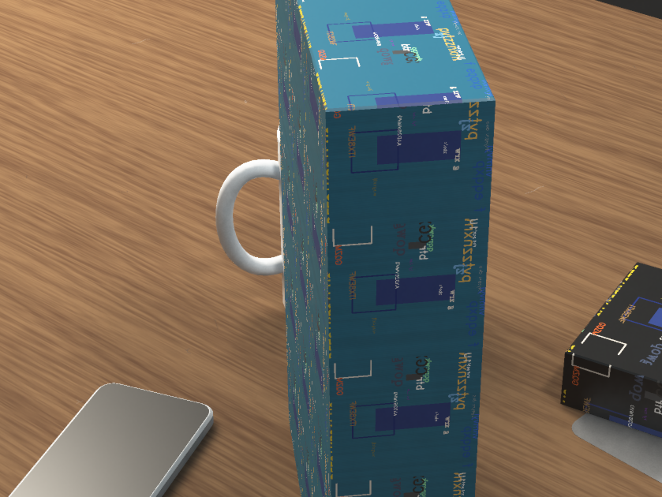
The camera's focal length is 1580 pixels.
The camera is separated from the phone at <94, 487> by 78 cm.
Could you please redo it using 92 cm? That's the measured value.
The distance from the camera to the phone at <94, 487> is 92 cm.
